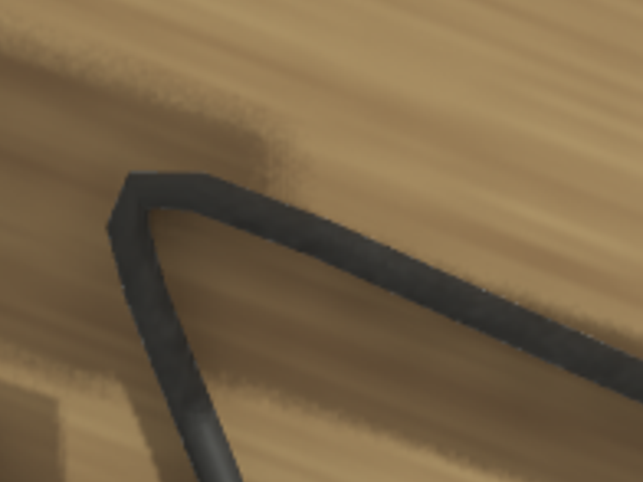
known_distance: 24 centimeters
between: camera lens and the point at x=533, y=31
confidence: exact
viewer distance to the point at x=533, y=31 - 24 centimeters
